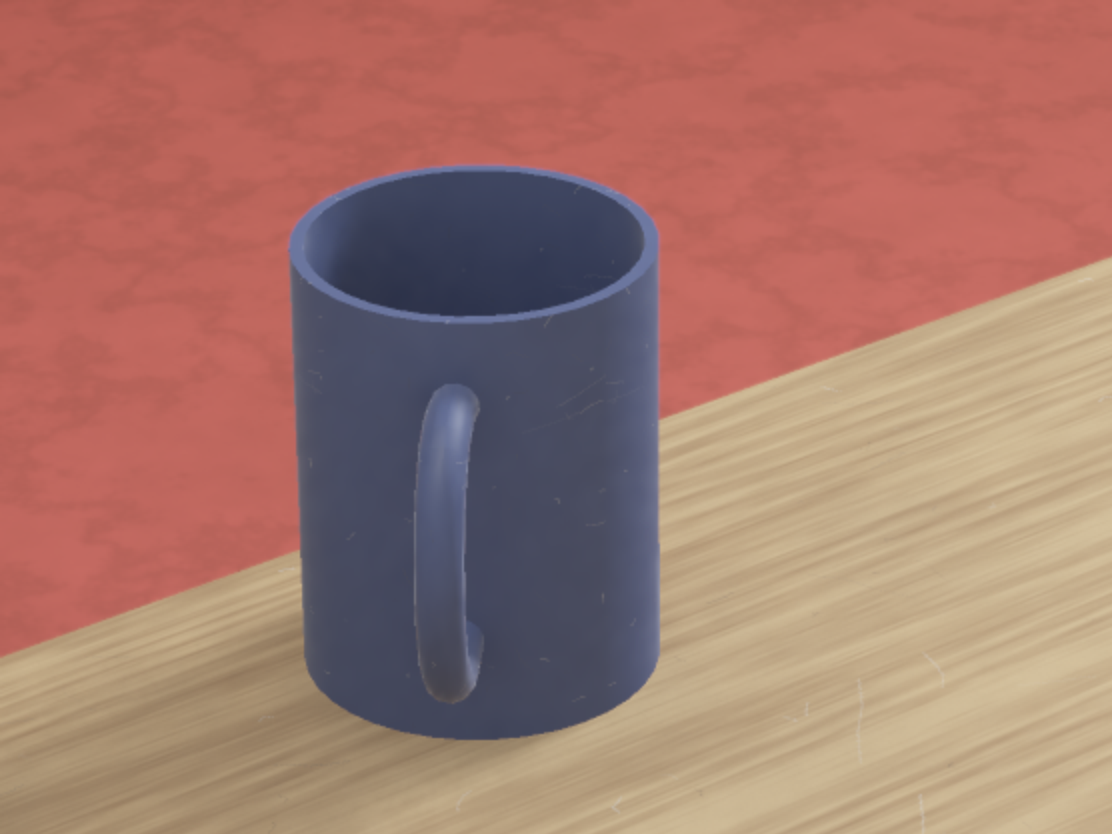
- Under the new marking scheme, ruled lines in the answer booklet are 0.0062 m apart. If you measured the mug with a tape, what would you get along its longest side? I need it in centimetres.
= 12.2
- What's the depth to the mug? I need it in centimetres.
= 101.5
